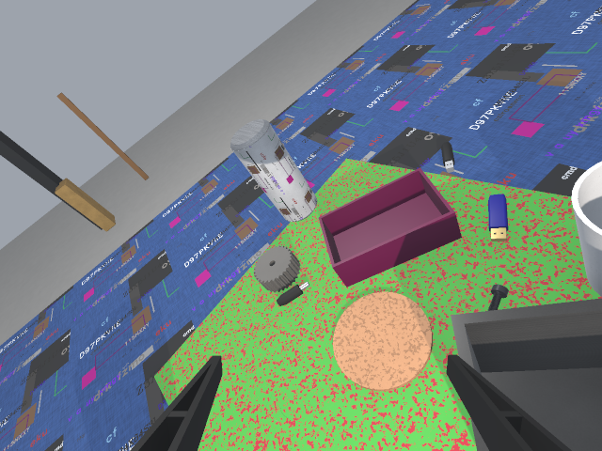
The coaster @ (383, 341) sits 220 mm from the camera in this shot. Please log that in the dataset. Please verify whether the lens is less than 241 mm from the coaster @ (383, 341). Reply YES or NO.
YES.
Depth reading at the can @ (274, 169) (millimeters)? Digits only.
300
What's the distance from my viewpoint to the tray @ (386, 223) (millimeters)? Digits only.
286
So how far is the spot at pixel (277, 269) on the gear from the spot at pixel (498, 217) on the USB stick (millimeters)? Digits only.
175
